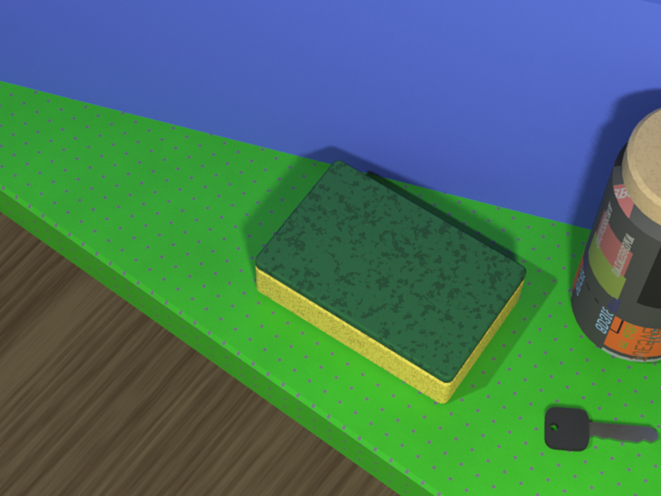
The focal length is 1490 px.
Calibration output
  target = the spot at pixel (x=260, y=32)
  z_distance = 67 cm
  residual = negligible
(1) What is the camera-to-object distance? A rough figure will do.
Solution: 67 cm
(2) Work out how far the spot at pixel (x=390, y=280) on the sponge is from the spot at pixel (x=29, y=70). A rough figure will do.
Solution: 22 cm
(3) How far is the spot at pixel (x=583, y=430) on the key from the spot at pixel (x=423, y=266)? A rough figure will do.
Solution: 10 cm
